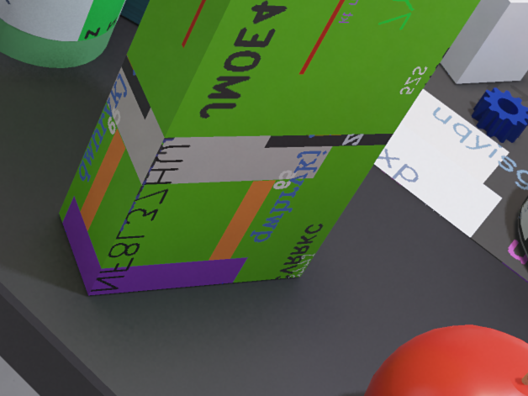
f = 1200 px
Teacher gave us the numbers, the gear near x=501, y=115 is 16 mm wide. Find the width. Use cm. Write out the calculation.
Actual size ≈ 1.6 cm (from the question)
So the width is 1.6 cm.
